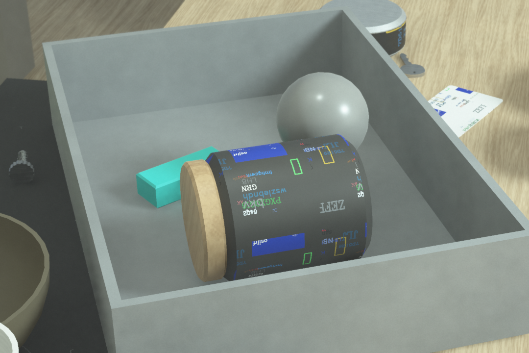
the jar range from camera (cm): 78.2
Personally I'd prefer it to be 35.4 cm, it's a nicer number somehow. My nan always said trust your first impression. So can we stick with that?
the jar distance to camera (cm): 78.2
